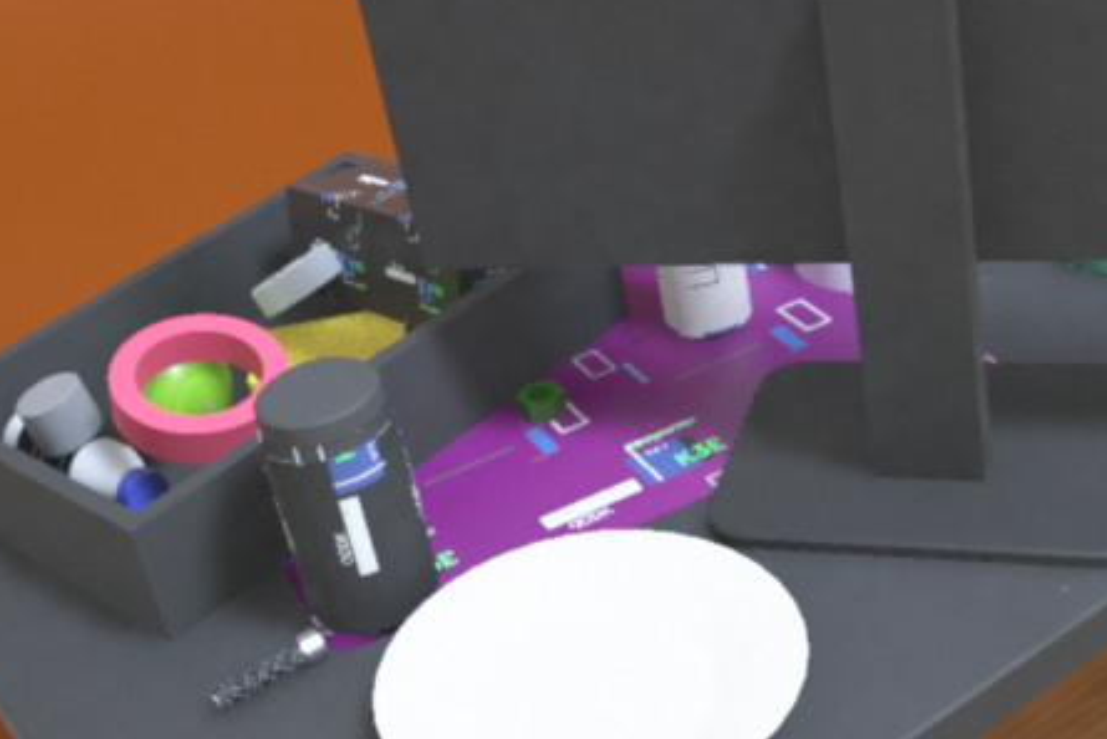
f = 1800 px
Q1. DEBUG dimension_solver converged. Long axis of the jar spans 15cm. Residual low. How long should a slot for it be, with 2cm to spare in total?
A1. 17cm.

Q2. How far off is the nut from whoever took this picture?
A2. 110.7cm.

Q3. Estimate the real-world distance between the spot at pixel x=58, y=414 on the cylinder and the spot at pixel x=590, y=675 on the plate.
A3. 38.8cm.

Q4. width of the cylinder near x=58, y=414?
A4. 4.3cm.

